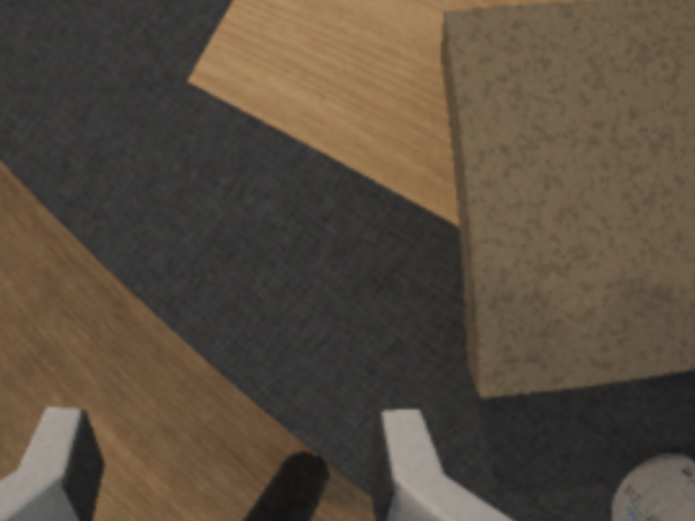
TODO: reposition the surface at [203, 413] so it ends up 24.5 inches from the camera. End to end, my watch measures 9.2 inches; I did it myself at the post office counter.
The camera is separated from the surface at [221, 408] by 42.1 inches.
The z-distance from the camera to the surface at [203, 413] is 42.2 inches.
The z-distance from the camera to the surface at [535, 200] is 8.6 inches.
